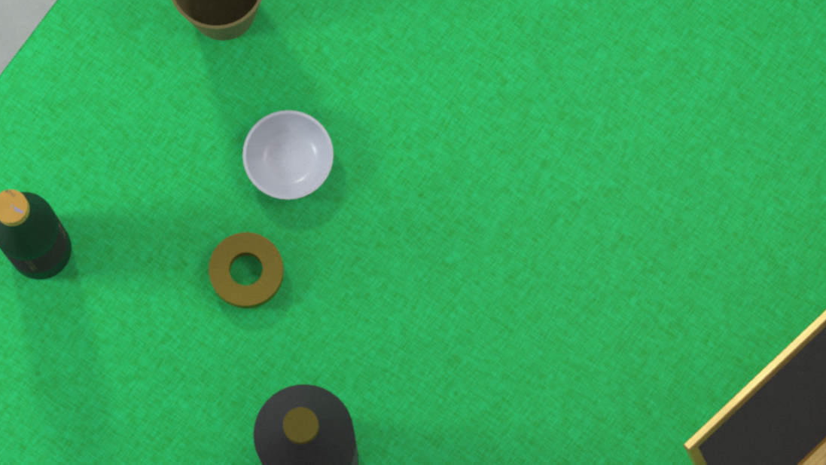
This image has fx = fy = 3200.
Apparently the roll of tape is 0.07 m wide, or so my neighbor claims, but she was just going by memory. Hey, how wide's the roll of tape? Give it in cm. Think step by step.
Depth ≈ 303.5 cm
Opposite edges: (208, 270), (283, 270)
Apparent size = 283 − 208 = 75 px
Real size = depth × apparent size ÷ focal length = 303.5 × 75 ÷ 3200 = 7.1 cm
